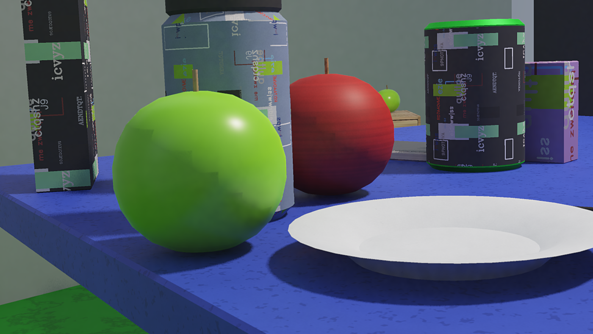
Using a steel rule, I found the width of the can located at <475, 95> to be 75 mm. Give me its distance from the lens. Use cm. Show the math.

Physical size = 7.5 cm (your figure)
Opposite edges: (425, 96), (524, 95)
Size in the image = sqrt((524 - 425)^2 + (96 - 95)^2) = 99 px
Focal length: about 820 px
Distance = focal length * physical size / size in the image = 820 * 7.5 / 99 = 62.1 cm
